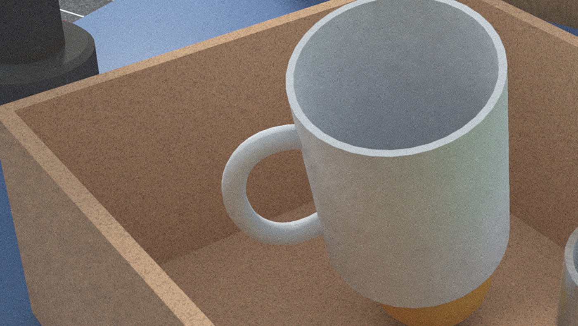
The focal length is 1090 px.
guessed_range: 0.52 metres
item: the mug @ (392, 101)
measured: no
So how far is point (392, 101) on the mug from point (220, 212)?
About 0.139 metres.
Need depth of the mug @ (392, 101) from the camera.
About 0.491 metres.
